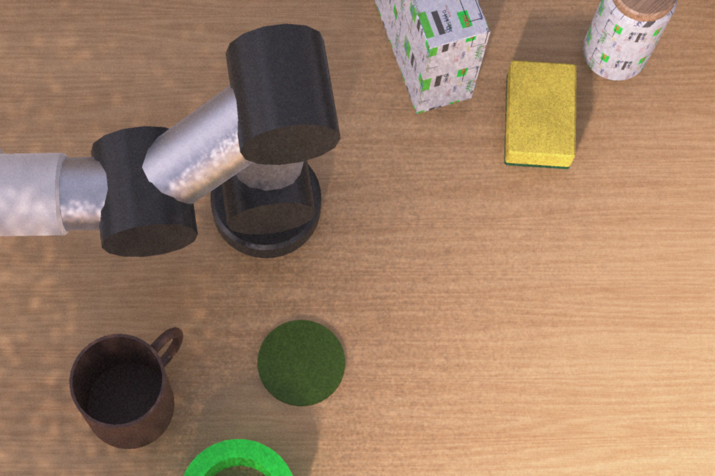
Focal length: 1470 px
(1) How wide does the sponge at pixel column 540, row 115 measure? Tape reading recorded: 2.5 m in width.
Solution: 2.5 m can't be right. It looks like about 0.07 m.
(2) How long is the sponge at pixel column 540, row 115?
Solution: close to 0.11 m
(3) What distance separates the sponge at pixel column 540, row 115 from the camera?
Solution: The sponge at pixel column 540, row 115 sits about 1.51 m away.
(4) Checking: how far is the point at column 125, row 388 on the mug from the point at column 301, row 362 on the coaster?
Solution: Close to 0.18 m.
